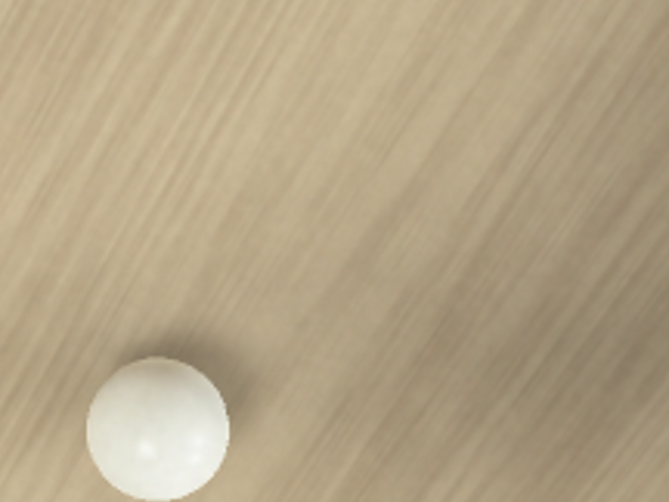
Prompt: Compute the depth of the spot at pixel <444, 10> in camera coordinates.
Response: roughly 23 centimeters

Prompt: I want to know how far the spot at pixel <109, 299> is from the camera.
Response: roughly 23.4 centimeters

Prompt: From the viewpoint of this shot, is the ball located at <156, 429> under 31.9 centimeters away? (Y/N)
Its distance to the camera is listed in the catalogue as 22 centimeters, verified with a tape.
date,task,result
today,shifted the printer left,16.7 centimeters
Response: Y

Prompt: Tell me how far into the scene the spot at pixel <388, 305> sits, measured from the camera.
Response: roughly 24.9 centimeters

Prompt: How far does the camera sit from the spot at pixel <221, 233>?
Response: roughly 23.9 centimeters

